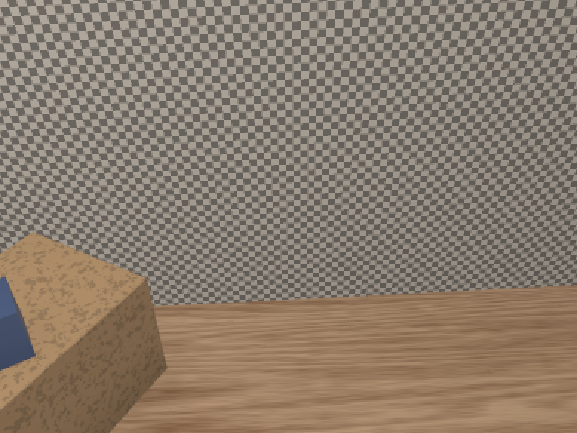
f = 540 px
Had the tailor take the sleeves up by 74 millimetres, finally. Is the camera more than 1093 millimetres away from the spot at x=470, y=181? No.
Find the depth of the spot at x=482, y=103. The z-distance from the camera to the spot at x=482, y=103 is 641 millimetres.
